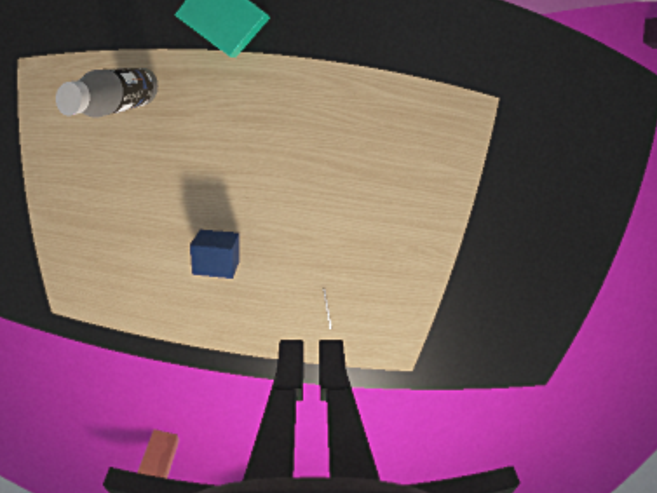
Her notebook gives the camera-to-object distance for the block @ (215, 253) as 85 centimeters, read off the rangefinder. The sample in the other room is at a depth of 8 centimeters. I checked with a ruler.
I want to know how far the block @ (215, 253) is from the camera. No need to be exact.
The stated value is 85 centimeters.

